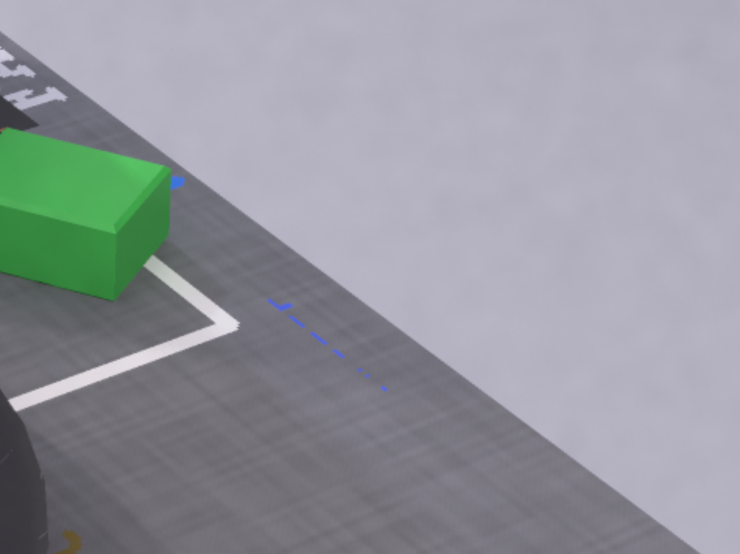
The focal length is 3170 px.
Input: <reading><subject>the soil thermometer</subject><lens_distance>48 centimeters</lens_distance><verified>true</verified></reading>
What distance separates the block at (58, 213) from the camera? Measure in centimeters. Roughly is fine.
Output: 58
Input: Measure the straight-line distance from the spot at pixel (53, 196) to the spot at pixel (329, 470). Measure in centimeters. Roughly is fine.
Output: 8
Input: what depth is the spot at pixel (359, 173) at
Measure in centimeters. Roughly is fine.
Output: 227
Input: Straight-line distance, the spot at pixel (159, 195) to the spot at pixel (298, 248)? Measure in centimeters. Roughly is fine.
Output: 158
